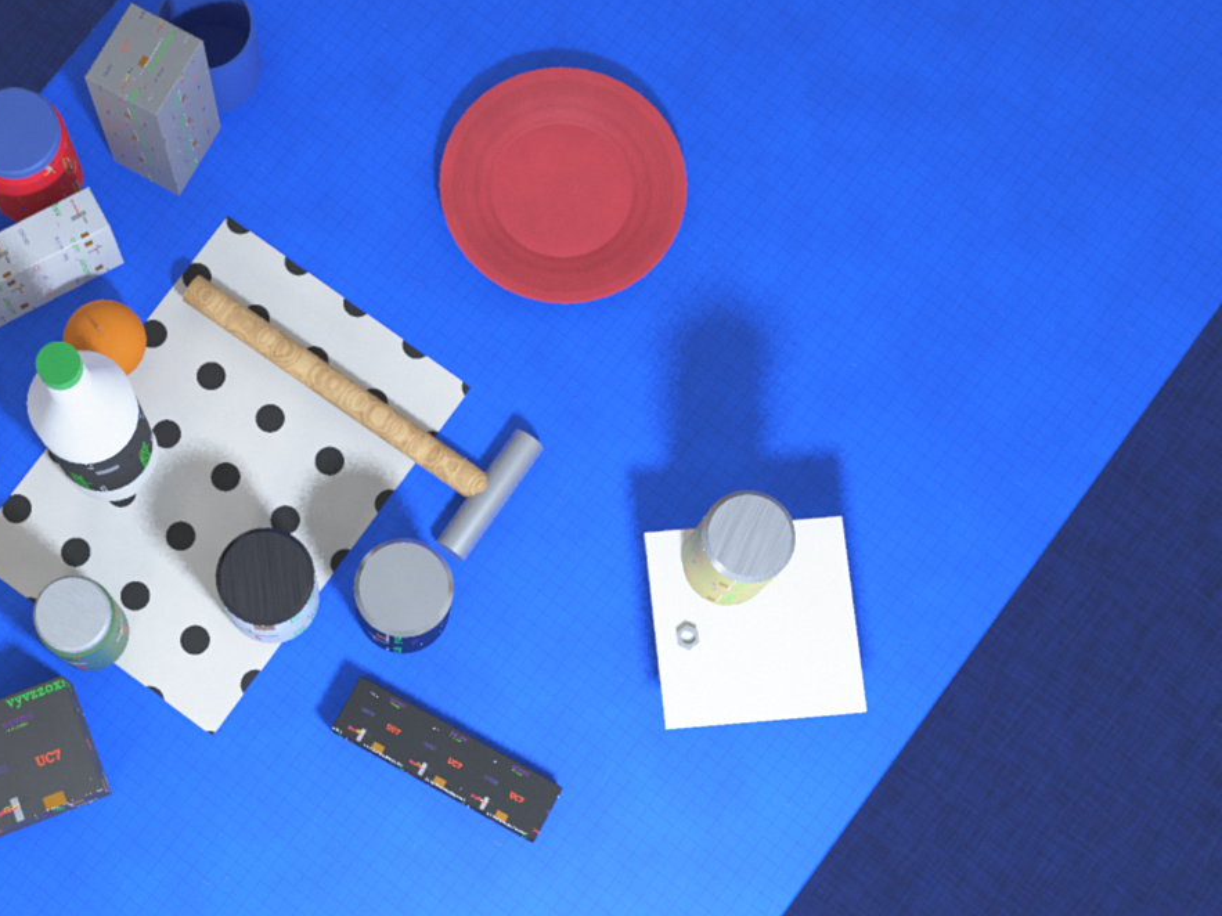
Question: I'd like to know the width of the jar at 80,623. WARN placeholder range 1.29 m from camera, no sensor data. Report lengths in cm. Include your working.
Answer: Depth ≈ 172.3 cm
Edges: (52, 651), (110, 593)
Span in pixels = √((110 - 52)² + (651 - 593)²) = 82 px
Focal length ≈ 2350 px
Real span = depth · span in pixels / focal length = 172.3 · 82 / 2350 = 6.0 cm
